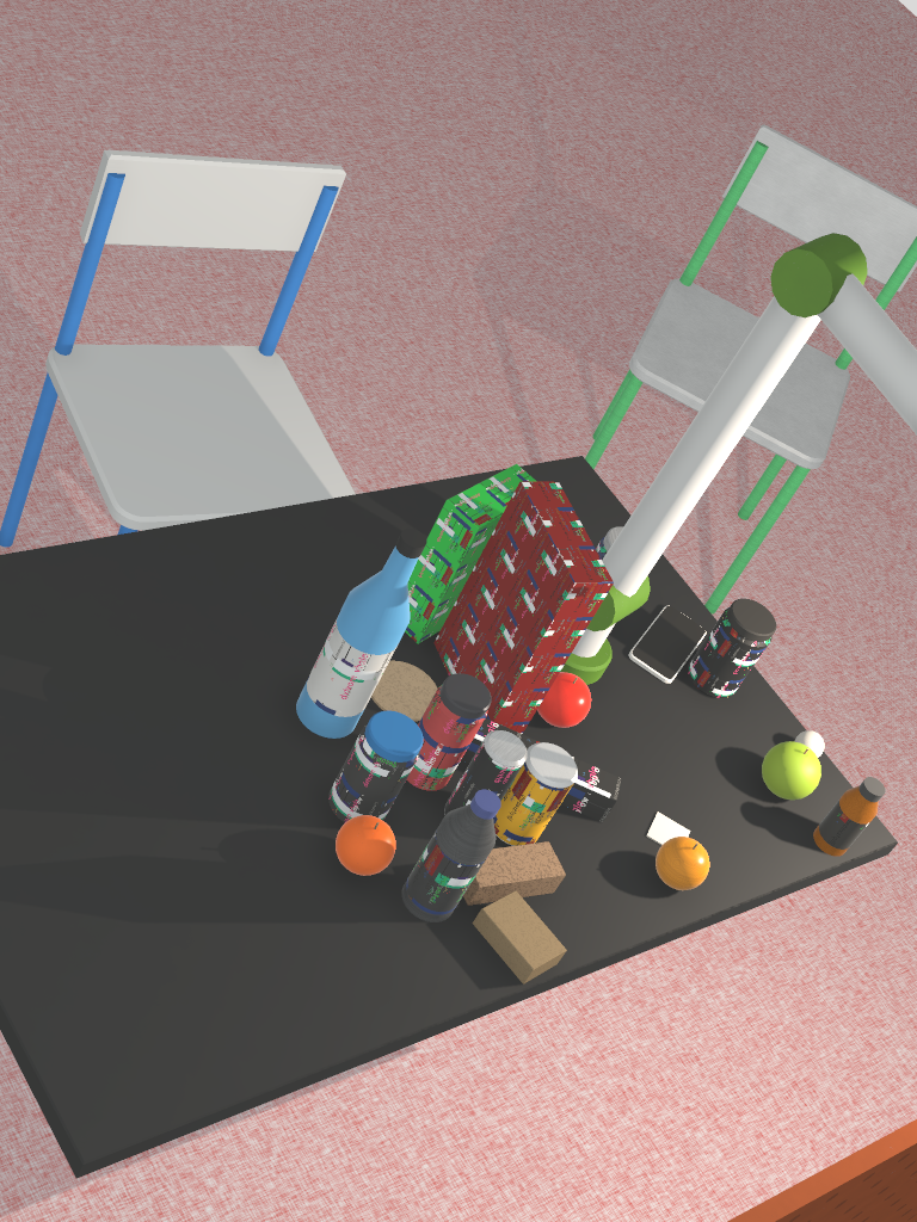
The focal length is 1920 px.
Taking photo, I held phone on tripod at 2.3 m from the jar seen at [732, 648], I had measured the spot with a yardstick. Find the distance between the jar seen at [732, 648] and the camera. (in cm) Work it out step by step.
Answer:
Distance from the camera ≈ 230.0 cm (as stated)
So the depth is 230.0 cm.
